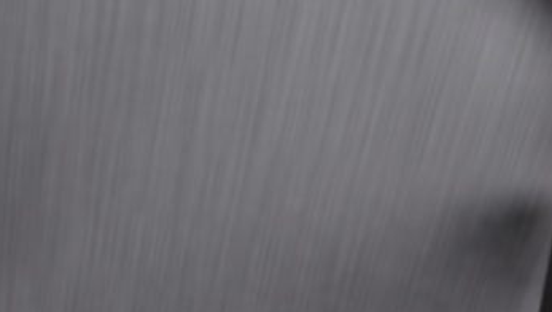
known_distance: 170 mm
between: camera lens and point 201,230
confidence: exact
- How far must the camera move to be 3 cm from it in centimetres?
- That comes to 14 cm.
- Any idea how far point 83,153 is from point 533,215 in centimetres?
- I get 5.7 cm.
